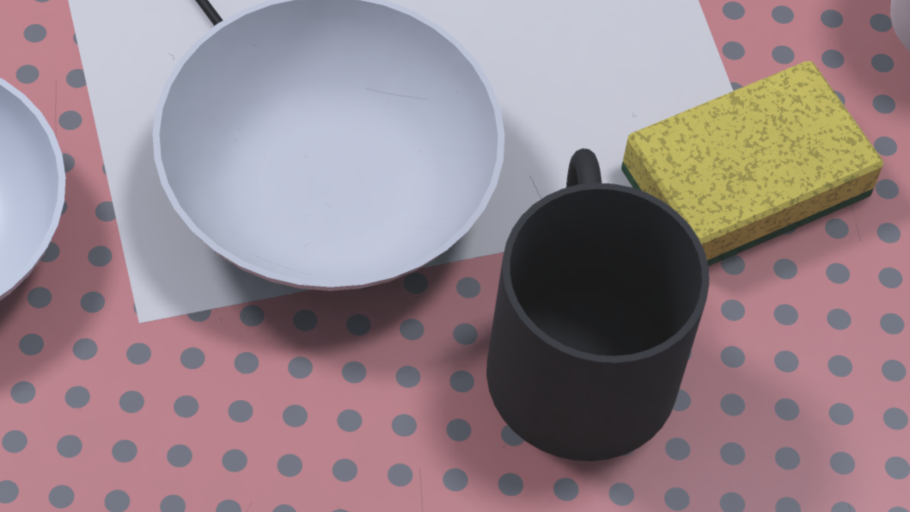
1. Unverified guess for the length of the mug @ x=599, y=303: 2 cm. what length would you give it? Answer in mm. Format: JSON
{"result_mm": 121}
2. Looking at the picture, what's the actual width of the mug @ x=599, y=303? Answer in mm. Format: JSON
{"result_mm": 82}
